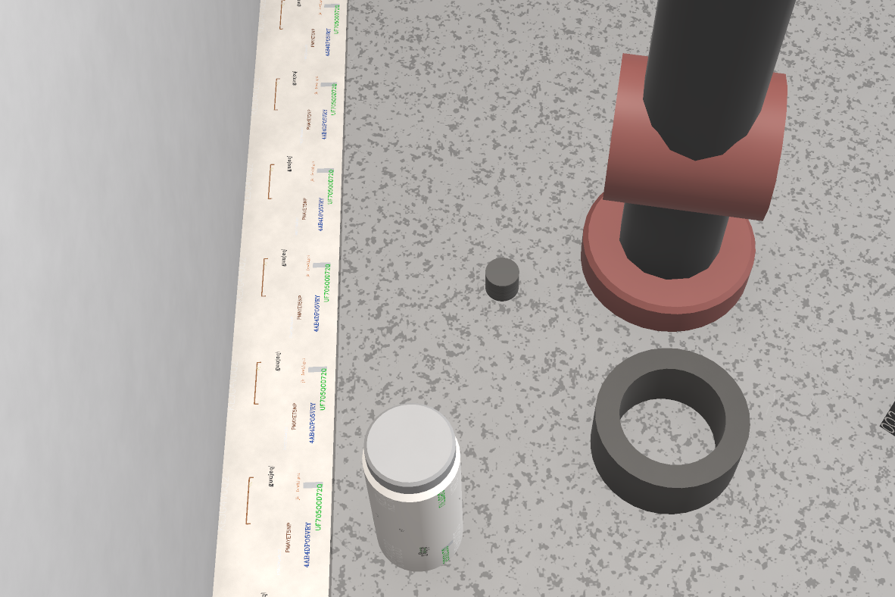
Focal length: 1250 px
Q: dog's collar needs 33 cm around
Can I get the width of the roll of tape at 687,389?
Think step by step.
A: Distance from the camera ~ 88.6 cm
Opposite edges: (594, 416), (745, 446)
Apparent size = sqrt((745 - 594)**2 + (446 - 416)**2) = 154 px
Actual size = distance from the camera * apparent size / focal length = 88.6 * 154 / 1250 = 10.9 cm
